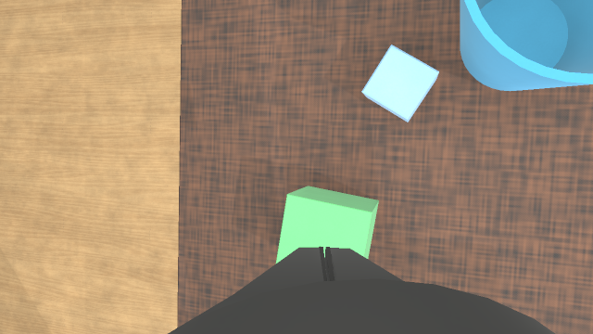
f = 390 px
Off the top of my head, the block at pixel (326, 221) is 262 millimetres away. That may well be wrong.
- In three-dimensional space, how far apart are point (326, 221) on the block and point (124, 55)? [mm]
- 1095 millimetres
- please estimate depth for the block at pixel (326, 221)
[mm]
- 207 millimetres
